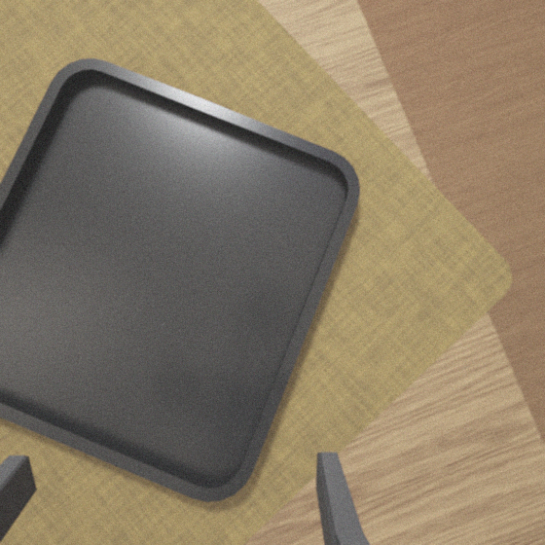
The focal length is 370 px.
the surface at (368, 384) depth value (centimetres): 23
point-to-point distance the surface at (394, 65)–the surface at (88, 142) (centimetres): 120
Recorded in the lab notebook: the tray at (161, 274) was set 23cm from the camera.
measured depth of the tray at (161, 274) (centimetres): 23
